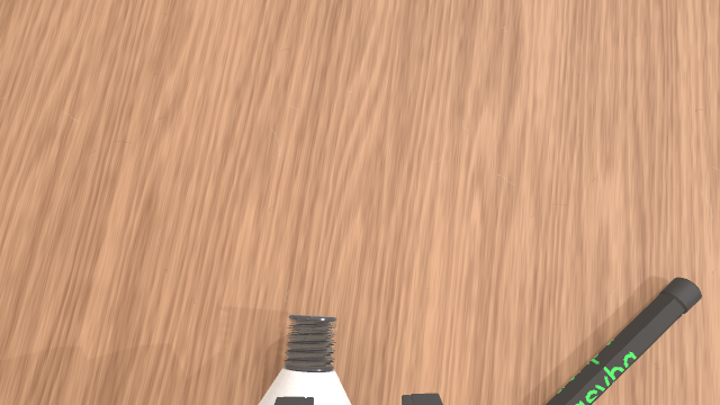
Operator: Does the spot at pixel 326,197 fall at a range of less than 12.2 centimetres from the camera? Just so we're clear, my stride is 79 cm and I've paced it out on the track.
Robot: No.
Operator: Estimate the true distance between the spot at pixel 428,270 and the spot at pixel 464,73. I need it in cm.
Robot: Close to 8.3 centimetres.
